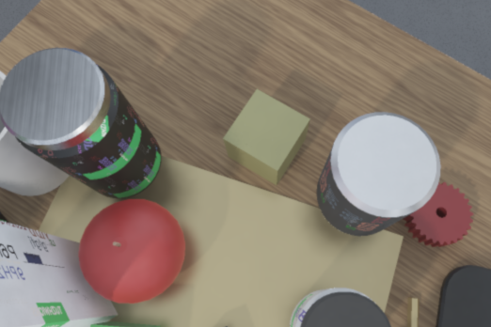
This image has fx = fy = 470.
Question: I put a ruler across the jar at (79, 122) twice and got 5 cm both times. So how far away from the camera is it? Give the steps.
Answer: Physical size = 5.0 cm (from the question)
Edge pixels: (46, 161), (118, 88)
Apparent size = sqrt((118 - 46)^2 + (161 - 88)^2) = 103 px
Distance from the camera = focal length * physical size / apparent size = 470 * 5.0 / 103 = 22.8 cm
